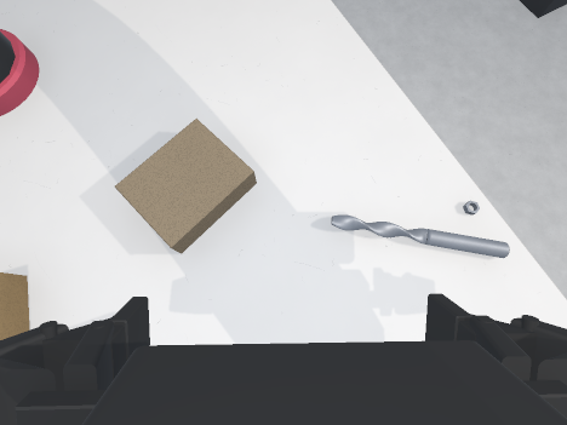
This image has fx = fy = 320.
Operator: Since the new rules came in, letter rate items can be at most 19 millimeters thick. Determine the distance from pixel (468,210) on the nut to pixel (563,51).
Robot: I'd say 1655 millimeters.
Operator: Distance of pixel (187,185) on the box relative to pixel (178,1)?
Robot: My estimate is 219 millimeters.
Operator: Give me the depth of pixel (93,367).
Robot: Its depth is about 79 millimeters.
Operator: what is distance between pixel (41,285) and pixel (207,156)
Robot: 160 millimeters
